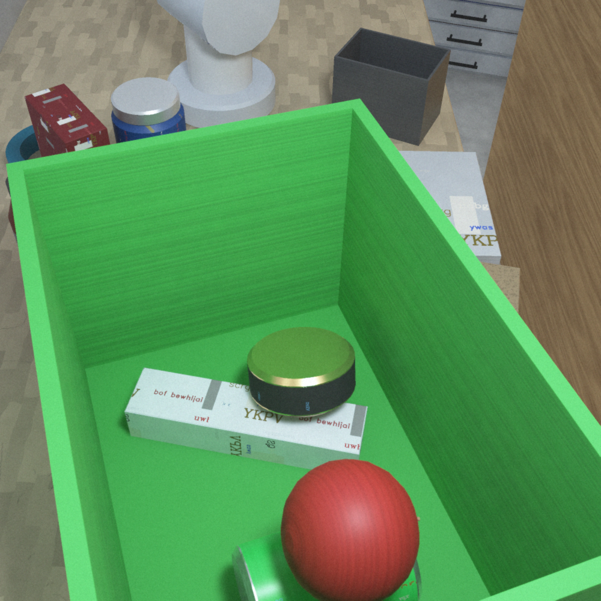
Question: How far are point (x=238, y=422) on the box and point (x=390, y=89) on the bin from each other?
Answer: 46.7 cm

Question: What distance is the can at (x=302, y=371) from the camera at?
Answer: 57.1 cm

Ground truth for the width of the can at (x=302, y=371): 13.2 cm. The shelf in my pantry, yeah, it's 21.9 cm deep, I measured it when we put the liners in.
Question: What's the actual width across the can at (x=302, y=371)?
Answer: 13.2 cm

